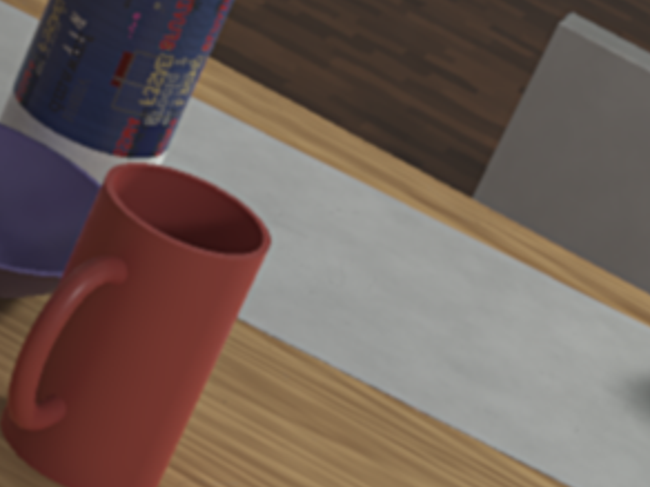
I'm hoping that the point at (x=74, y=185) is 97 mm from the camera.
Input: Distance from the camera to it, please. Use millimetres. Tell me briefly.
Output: Maybe 1165 mm.
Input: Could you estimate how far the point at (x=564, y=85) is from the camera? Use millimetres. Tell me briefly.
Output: Close to 3907 mm.
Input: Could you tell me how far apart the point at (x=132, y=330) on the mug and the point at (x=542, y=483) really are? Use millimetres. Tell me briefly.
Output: Just about 268 mm.
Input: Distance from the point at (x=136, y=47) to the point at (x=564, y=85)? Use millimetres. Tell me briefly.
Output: I'd say 2792 mm.
